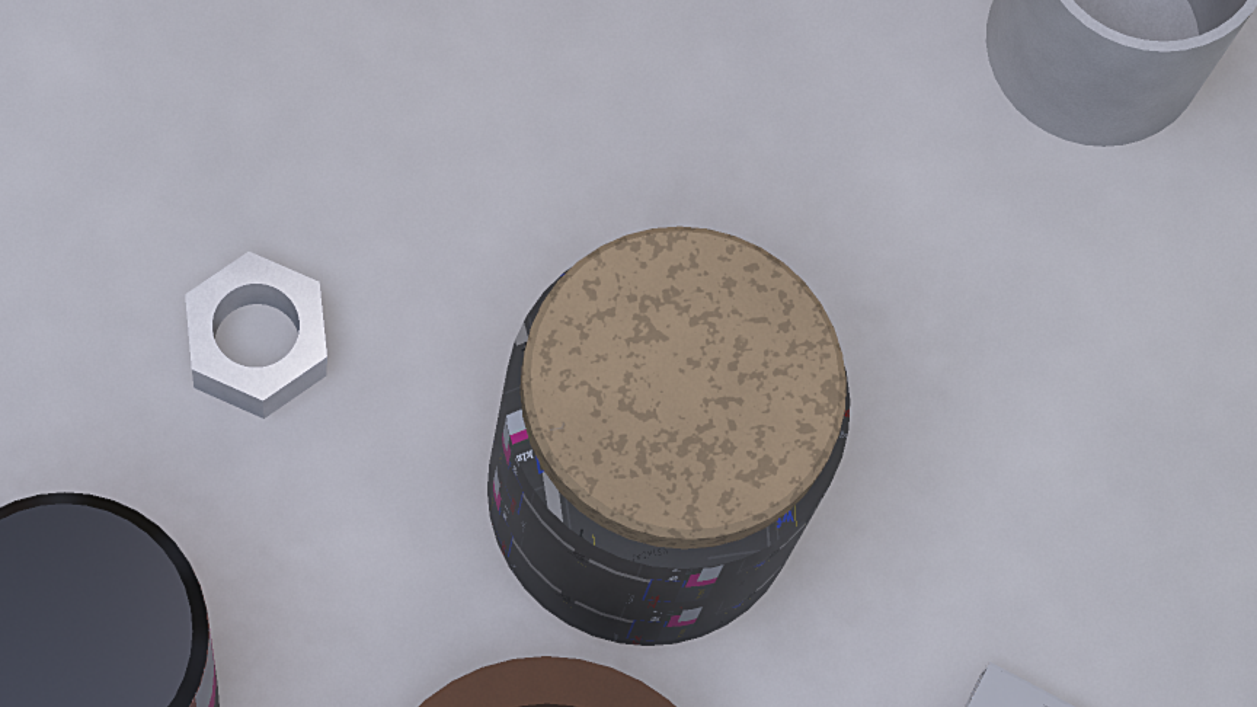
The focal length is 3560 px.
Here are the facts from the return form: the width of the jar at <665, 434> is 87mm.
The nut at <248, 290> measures 38mm across.
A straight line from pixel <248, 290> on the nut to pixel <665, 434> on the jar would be 171mm long.
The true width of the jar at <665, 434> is 87mm.
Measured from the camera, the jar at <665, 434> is 897mm away.
